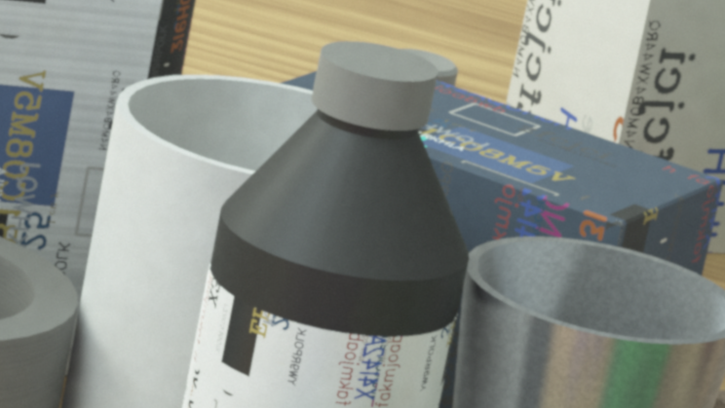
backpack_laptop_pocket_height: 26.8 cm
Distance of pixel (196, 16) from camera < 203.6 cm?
Yes.
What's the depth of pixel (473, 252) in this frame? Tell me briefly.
Around 122.3 cm.
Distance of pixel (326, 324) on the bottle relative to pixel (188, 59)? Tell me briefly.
52.5 cm
